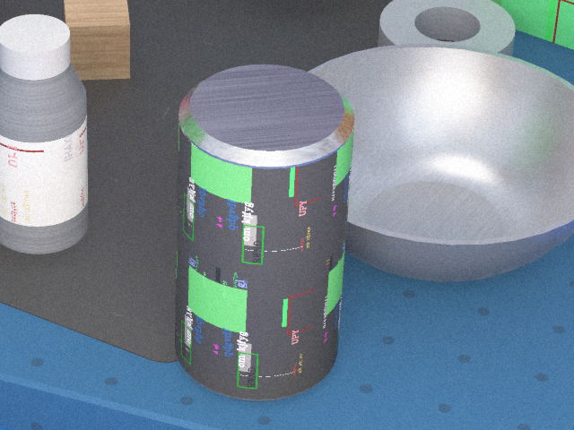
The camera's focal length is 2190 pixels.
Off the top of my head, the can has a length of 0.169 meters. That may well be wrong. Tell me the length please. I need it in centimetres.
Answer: 13.3
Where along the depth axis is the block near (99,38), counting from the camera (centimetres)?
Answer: 103.7
